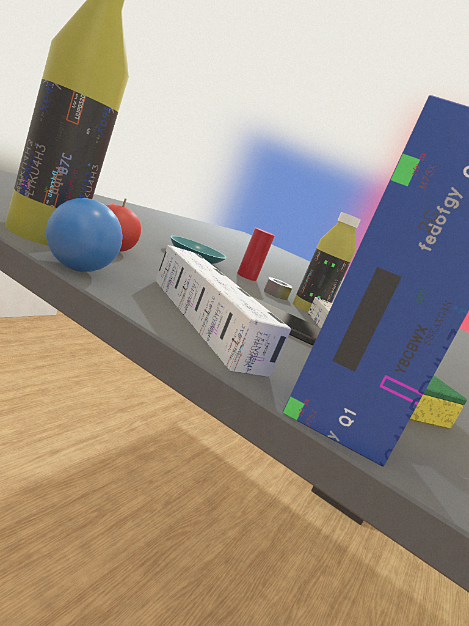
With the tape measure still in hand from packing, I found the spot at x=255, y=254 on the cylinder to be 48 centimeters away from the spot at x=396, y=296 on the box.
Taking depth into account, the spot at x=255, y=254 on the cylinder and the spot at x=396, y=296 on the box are 48 centimeters apart.
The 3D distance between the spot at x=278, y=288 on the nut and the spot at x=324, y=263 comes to 8 centimeters.
